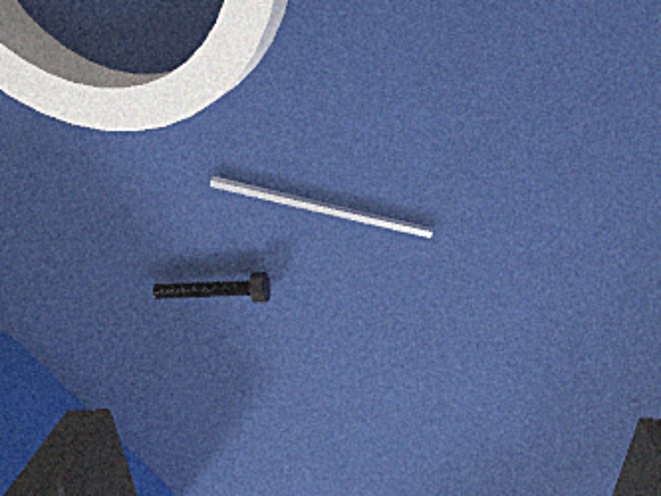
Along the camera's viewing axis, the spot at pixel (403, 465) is 10 inches out.
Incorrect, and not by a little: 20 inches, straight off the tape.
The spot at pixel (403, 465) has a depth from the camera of 20 inches.
